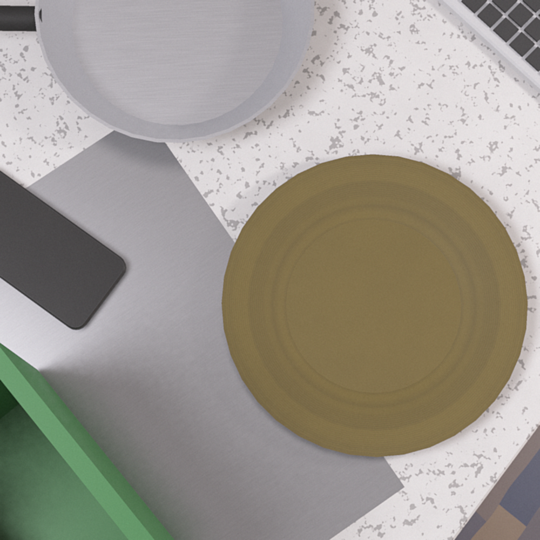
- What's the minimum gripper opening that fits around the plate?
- Approx. 0.26 m
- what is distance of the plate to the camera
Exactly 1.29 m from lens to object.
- 1.29 m
